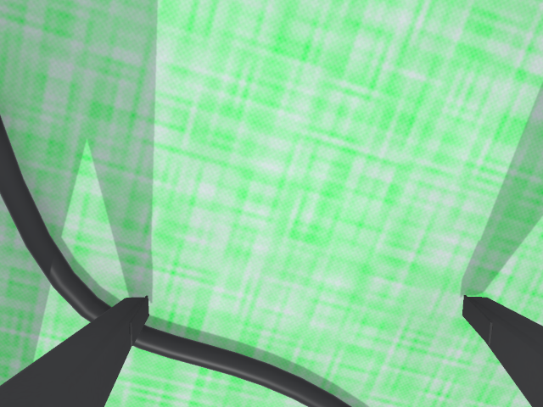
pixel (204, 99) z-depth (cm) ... 12.4
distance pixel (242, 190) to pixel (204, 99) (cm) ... 2.5
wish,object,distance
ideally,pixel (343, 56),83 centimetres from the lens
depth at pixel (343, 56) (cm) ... 12.2
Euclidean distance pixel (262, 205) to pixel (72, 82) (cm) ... 5.6
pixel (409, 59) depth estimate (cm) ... 12.2
